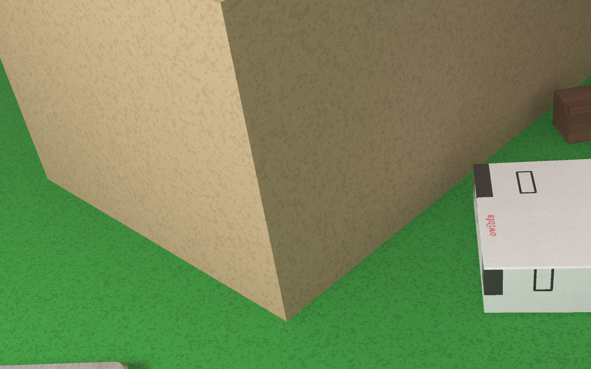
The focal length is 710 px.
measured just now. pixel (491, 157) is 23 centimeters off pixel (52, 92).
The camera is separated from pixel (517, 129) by 39.5 centimeters.
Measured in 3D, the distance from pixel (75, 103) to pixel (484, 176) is 19.7 centimeters.
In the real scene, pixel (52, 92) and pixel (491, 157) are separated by 23 centimeters, point to point.
